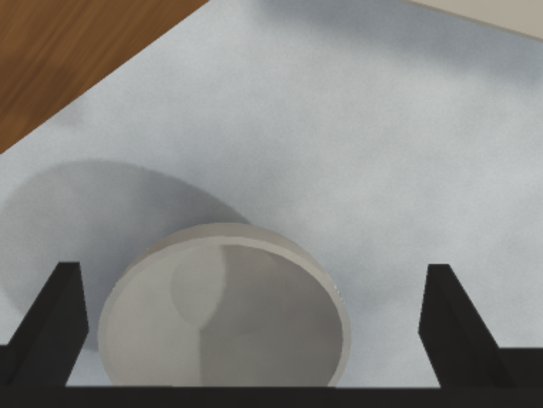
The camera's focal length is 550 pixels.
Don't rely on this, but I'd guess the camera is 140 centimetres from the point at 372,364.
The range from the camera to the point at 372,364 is 25.4 centimetres.
